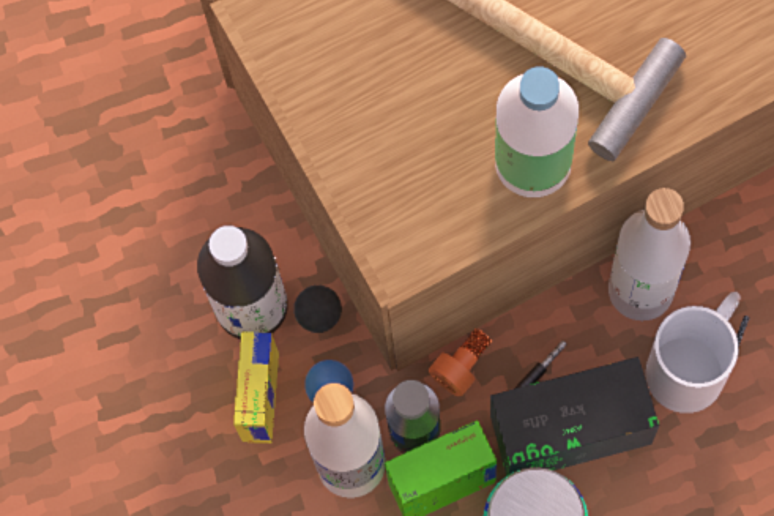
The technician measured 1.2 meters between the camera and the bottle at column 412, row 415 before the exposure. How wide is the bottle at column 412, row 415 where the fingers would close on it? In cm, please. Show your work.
Distance from the camera = 120.0 cm (from the question)
Edge pixels: (387, 425), (438, 402)
Size in pixels = sqrt((438 - 387)^2 + (425 - 402)^2) = 56 px
Focal length ≈ 1930 px
True size = distance from the camera * size in pixels / focal length = 120.0 * 56 / 1930 = 3.5 cm
